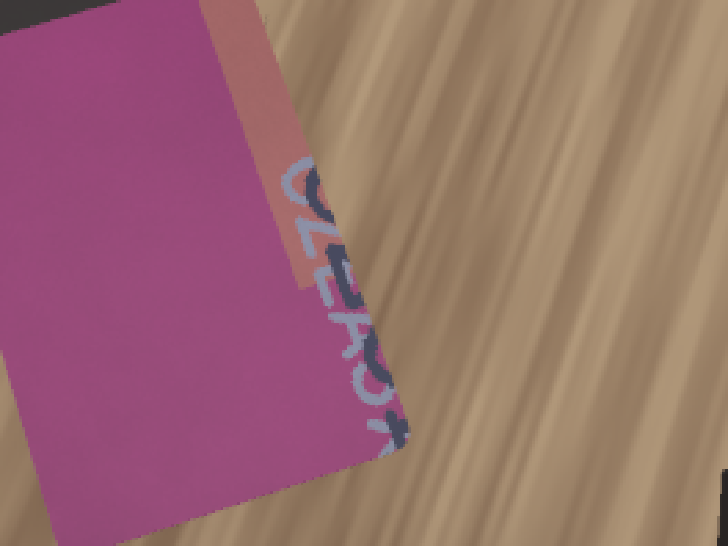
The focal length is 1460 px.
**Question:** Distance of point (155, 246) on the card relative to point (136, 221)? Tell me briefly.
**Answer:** About 0.005 meters apart.

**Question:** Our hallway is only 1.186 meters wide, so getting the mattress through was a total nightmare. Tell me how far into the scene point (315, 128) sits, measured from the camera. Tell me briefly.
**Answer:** About 0.228 meters from the camera.

